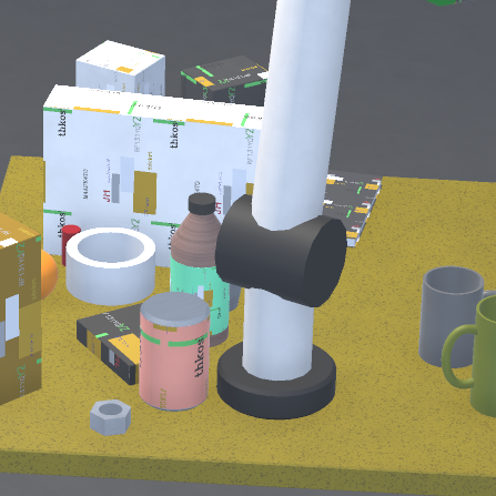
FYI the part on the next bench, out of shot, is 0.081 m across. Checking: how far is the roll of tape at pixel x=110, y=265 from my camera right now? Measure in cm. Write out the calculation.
True size ≈ 9.9 cm
Edge pixels: (67, 266), (154, 266)
Apparent size = 154 − 67 = 87 px
Focal length ≈ 3230 px
Distance from the camera = focal length × true size / apparent size = 3230 × 9.9 / 87 = 367.6 cm
